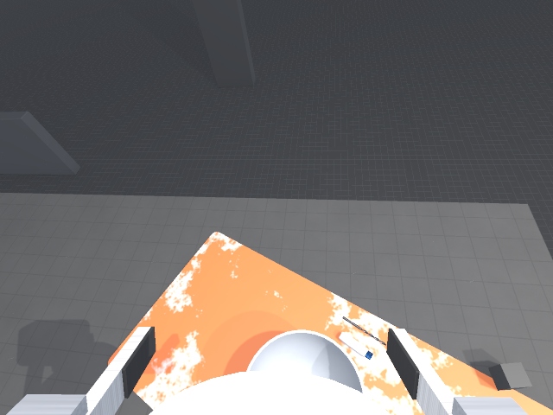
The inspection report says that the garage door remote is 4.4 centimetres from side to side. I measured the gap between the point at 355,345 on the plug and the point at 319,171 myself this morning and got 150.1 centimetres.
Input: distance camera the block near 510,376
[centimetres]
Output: ~35.9 centimetres
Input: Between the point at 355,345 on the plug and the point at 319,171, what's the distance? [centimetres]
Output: 150.1 centimetres
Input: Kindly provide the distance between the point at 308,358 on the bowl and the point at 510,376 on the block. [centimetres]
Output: ~24.1 centimetres
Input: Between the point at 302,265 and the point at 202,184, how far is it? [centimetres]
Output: ~150.7 centimetres
